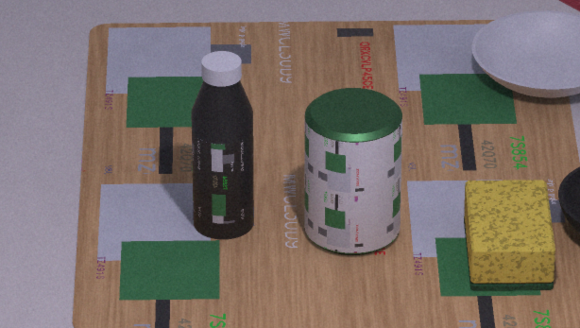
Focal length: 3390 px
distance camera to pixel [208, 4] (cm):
291
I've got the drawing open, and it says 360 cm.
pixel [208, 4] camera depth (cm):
360
